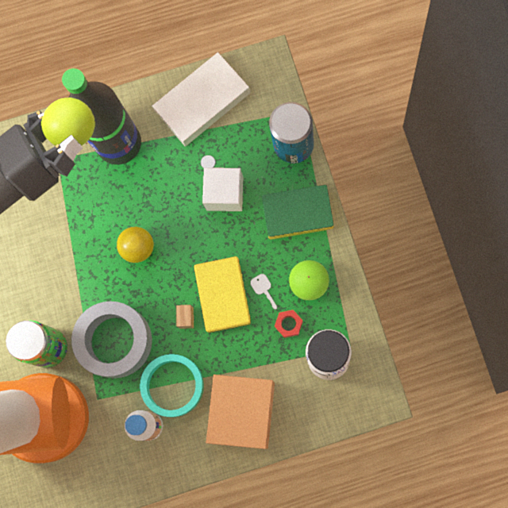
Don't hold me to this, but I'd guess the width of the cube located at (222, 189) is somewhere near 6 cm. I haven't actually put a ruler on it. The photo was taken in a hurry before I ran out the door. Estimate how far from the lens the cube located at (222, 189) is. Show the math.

True size ≈ 6.1 cm
Edge pixels: (203, 189), (242, 190)
Apparent size = √((242 - 203)² + (190 - 189)²) = 39 px
Focal length ≈ 1050 px
Distance from the camera = focal length × true size / apparent size = 1050 × 6.1 / 39 = 164.2 cm
